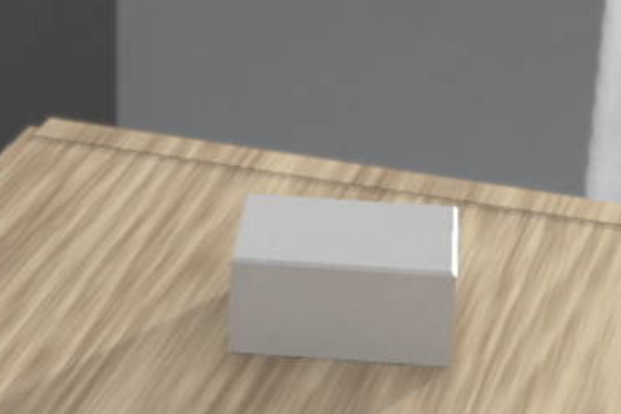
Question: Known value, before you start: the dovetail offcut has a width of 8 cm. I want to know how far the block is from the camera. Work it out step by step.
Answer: Actual size ≈ 4.6 cm
Endpoints: (229, 272), (455, 287)
Size in pixels = √((455 - 229)² + (287 - 272)²) = 226 px
Focal length ≈ 2210 px
Depth = focal length · actual size / size in pixels = 2210 · 4.6 / 226 = 45.0 cm
